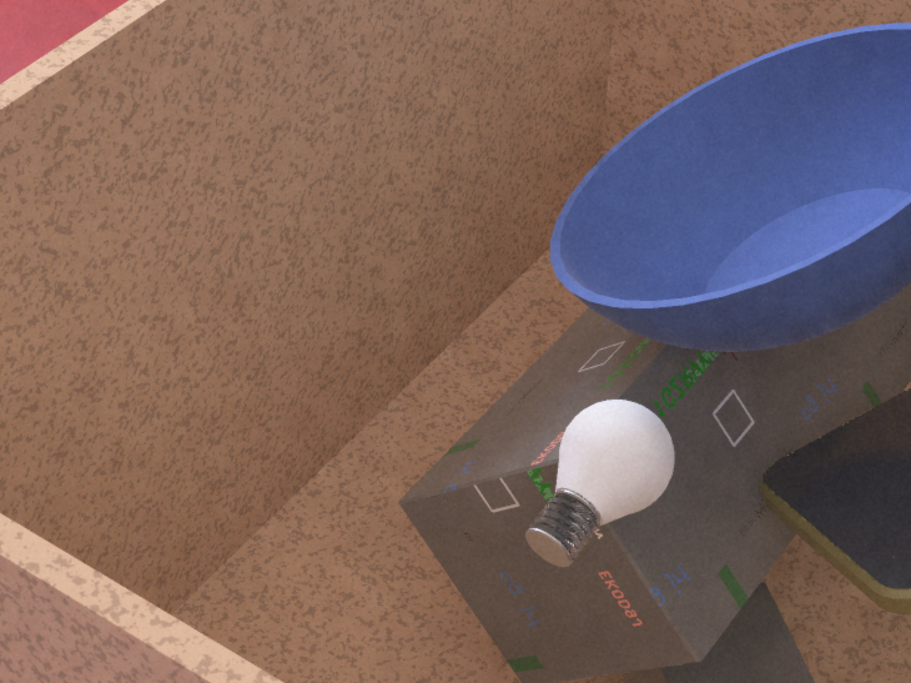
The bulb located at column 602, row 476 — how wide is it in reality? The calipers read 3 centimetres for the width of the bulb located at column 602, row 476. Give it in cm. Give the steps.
Physical span = 3.0 cm (your figure)
So the width is 3.0 cm.
